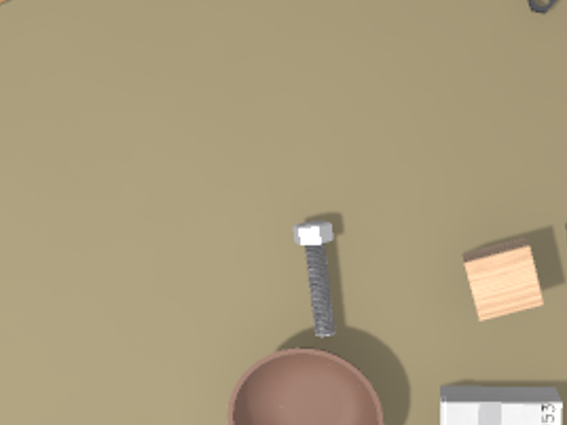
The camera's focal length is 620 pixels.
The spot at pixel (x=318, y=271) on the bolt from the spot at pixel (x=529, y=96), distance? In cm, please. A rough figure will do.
15 centimeters
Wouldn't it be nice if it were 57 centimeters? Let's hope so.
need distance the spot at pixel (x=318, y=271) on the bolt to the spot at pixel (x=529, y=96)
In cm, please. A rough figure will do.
15 centimeters
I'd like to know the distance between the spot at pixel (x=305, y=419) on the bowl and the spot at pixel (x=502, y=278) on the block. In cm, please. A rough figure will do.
15 centimeters
